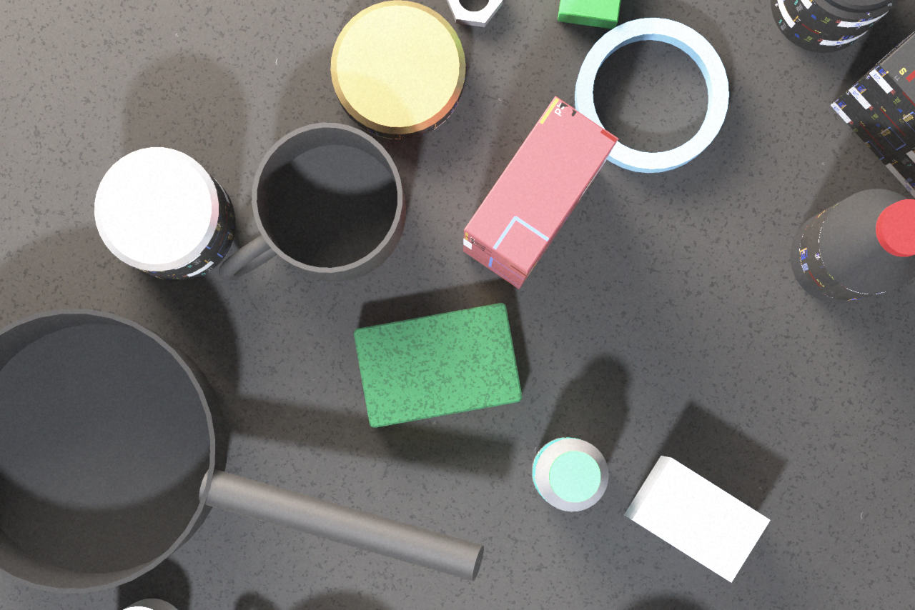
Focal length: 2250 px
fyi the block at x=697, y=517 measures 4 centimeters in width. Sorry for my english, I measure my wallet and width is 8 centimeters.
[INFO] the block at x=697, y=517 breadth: 4 centimeters
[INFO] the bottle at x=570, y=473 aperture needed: 4 centimeters
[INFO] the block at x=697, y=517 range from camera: 125 centimeters
